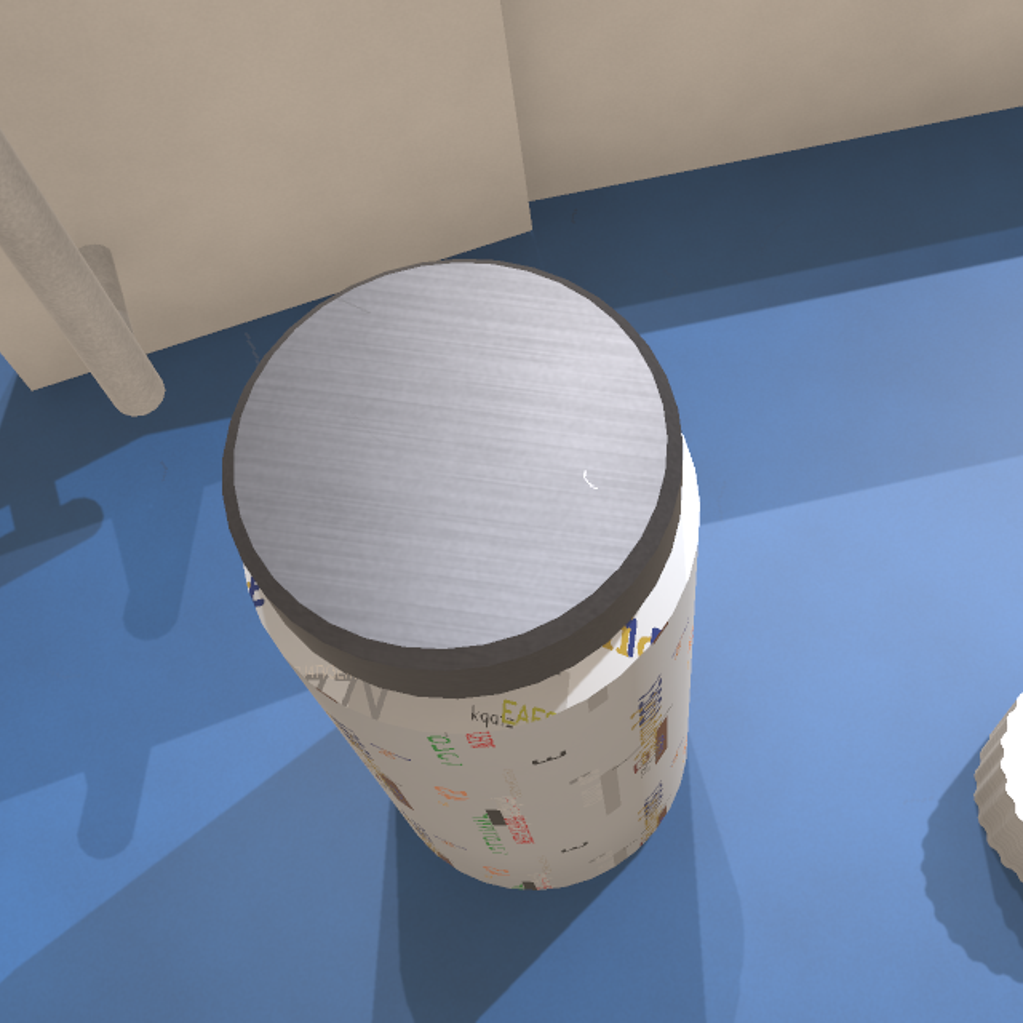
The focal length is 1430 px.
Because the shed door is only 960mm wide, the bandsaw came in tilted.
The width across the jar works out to 58mm.
